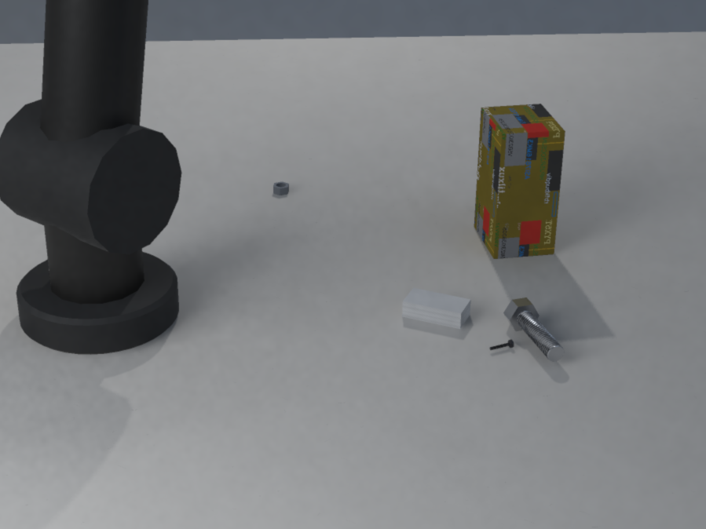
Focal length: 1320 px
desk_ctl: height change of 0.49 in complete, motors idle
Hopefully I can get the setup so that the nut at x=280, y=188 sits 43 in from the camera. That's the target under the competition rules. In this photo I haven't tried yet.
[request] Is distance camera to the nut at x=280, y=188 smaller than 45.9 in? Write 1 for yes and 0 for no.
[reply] 0
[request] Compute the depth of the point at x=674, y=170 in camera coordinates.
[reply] Roughly 58.5 in from the viewpoint.
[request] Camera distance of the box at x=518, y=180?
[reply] About 49.4 in.
